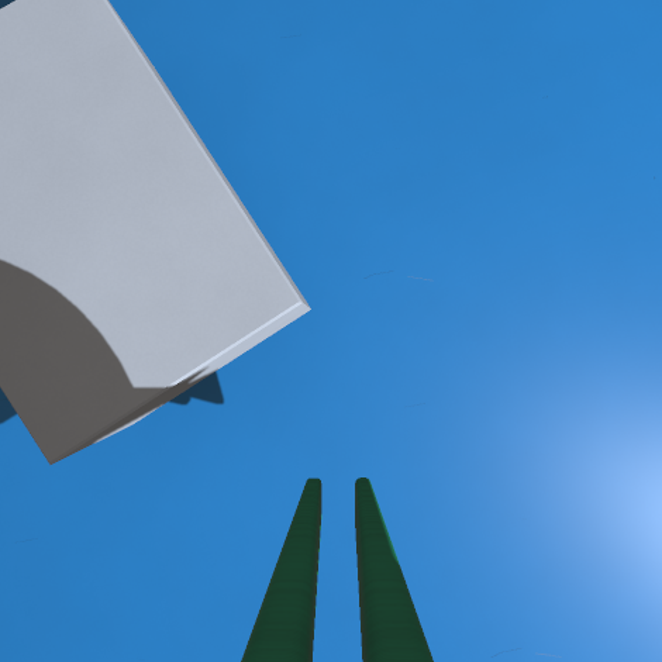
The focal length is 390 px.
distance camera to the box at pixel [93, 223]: 11 cm
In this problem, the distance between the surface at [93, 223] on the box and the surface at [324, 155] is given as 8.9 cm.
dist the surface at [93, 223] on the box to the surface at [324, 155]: 8.9 cm
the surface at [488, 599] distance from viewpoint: 16 cm
